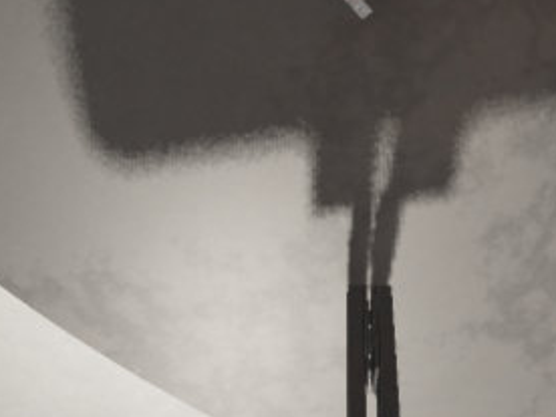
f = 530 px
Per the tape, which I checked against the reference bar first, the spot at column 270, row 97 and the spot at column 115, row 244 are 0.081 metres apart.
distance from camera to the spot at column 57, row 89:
0.167 metres
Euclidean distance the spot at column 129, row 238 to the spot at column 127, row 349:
0.057 metres
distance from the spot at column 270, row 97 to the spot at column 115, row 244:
0.081 metres
